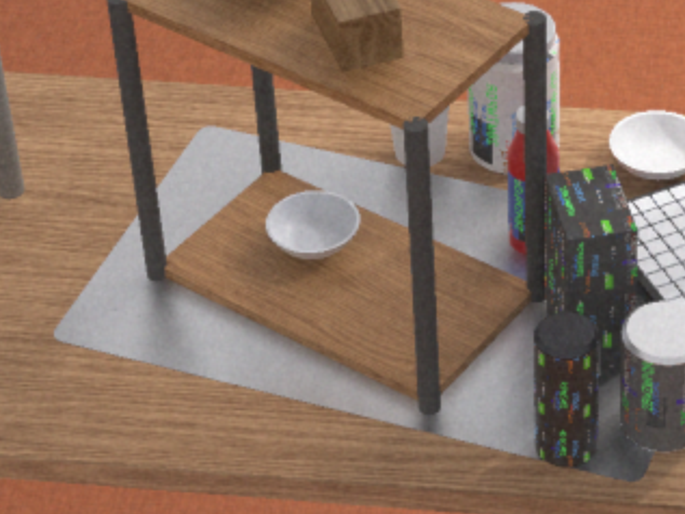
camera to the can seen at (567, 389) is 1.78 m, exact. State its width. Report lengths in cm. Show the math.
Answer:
Depth ≈ 178.0 cm (given)
Endpoints: (534, 389), (597, 389)
Size in the image = 597 − 534 = 63 px
Focal length ≈ 2340 px
True size = depth × size in the image / focal length = 178.0 × 63 / 2340 = 4.8 cm
